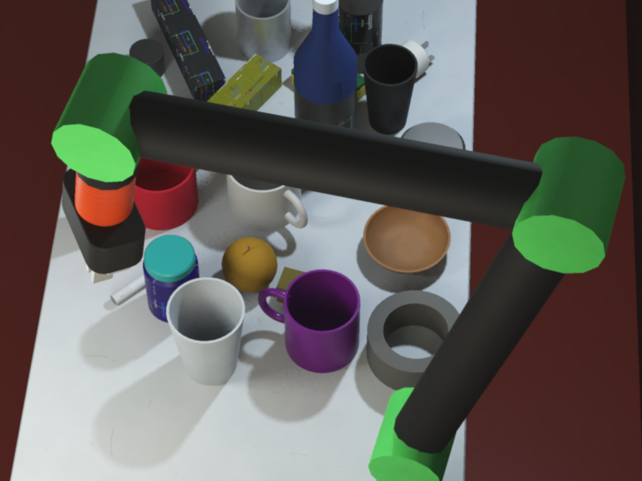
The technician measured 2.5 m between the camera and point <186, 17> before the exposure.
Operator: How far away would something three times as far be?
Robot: 7.5 m.
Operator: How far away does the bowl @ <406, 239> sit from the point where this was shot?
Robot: Around 2.33 m.
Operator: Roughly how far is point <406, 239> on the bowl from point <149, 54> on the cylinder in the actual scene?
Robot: Around 0.43 m.
